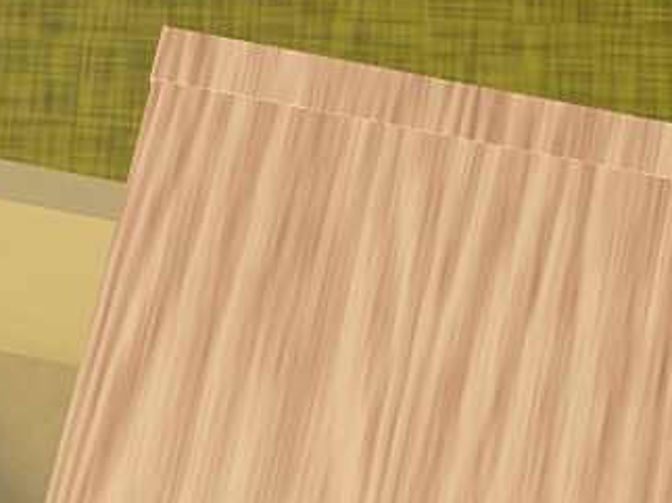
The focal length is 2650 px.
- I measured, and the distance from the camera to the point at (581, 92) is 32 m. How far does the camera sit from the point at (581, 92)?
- That 32 m doesn't fit this picture. I'd estimate 31.6 inches.
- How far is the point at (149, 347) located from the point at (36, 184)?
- Straight line: 2.5 inches.
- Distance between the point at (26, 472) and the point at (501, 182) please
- About 6.9 inches, straight-line.
